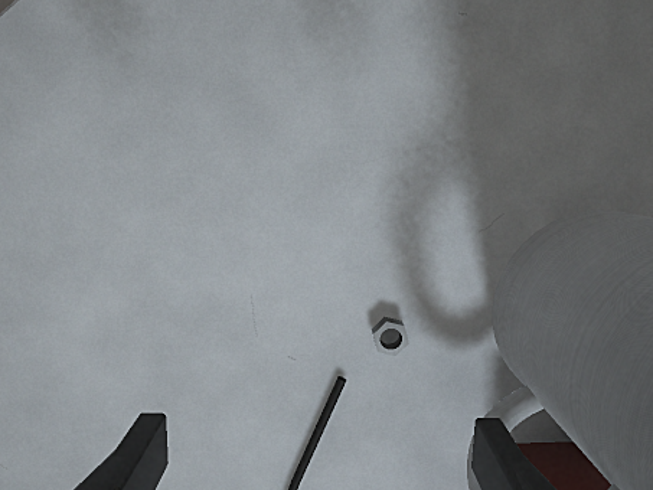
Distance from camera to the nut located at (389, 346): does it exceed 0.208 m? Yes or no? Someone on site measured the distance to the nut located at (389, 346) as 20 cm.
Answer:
No
